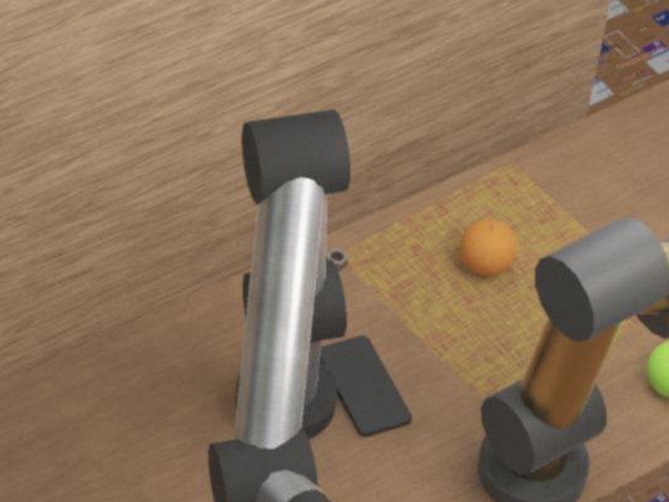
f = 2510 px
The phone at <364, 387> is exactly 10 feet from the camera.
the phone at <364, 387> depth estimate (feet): 10
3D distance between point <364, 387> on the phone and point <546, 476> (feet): 0.9
